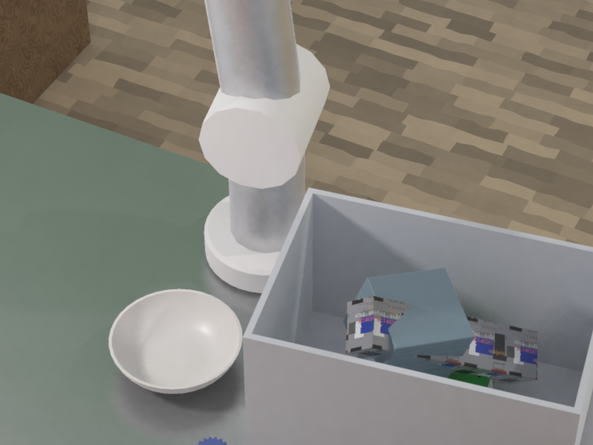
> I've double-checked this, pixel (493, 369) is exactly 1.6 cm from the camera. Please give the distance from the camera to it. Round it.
It looks closer to 1.6 m, so I'd double-check that 1.6 cm.
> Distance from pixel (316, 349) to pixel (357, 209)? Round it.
~0.2 m
